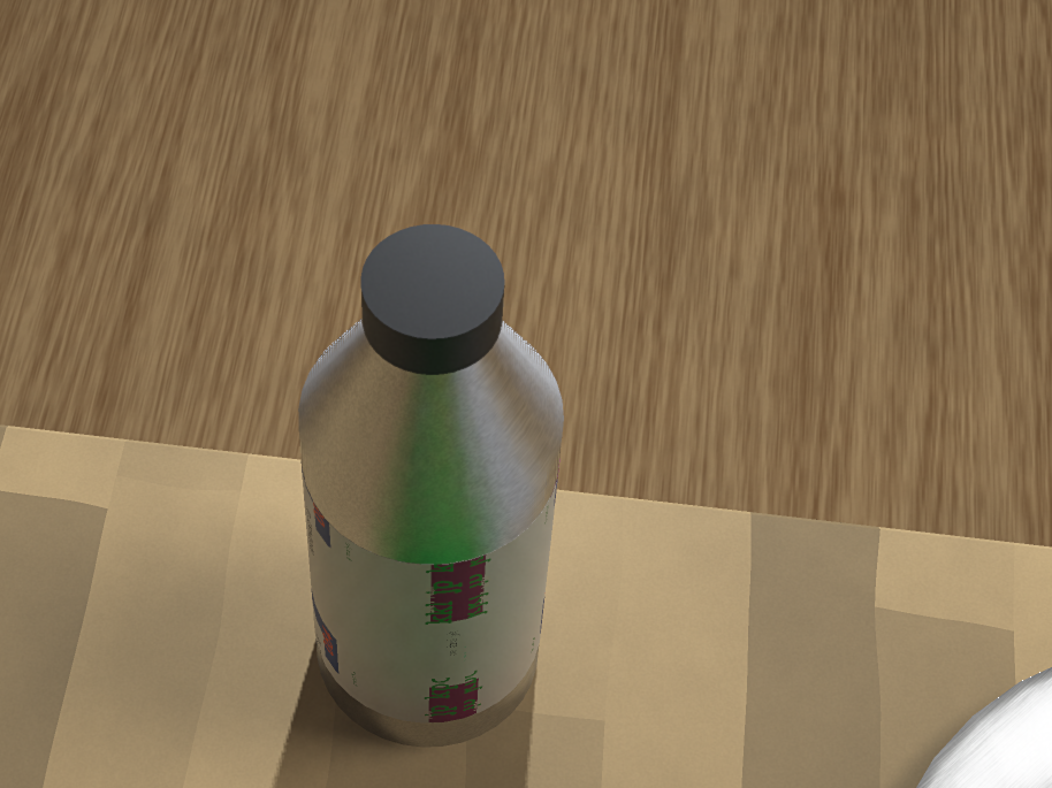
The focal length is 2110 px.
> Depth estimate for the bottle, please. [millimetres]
460 mm
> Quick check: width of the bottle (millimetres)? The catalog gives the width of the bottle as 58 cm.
58 cm can't be right. It looks like about 58 mm.
